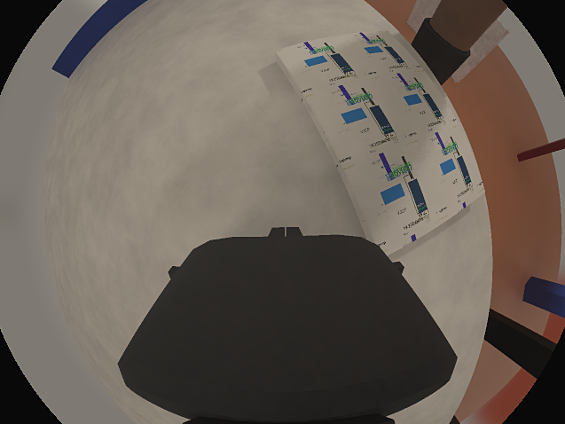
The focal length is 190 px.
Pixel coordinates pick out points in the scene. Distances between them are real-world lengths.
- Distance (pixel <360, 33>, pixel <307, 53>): 7.8 cm
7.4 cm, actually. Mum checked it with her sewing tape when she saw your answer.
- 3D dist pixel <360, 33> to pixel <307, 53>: 7.4 cm
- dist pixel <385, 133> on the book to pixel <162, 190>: 20.4 cm
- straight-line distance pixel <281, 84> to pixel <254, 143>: 6.5 cm
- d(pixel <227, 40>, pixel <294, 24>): 8.3 cm
